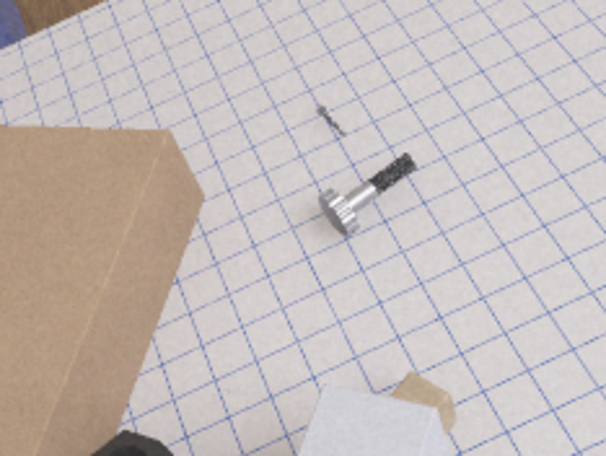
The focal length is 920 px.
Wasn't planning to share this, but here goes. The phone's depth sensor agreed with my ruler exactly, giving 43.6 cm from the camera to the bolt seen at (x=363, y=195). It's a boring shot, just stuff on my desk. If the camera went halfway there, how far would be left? 21.8 cm.
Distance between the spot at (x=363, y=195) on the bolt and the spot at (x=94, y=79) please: 21 cm.
